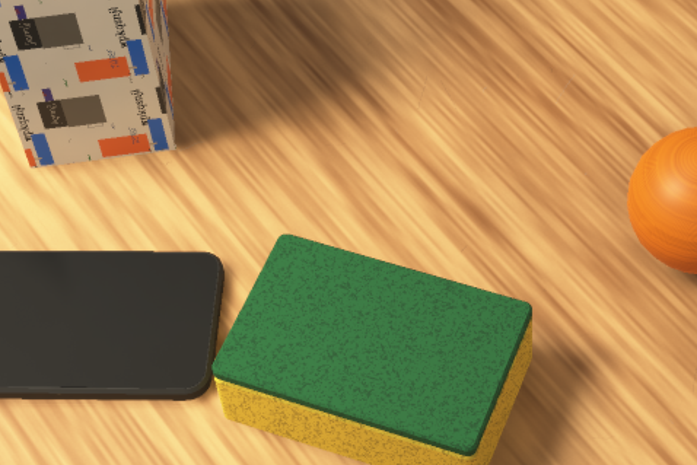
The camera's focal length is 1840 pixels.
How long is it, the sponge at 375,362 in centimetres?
It's about 12 centimetres long.

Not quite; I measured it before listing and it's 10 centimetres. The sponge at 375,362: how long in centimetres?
No need to estimate: it's 10 centimetres.

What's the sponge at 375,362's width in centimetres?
7 centimetres wide.

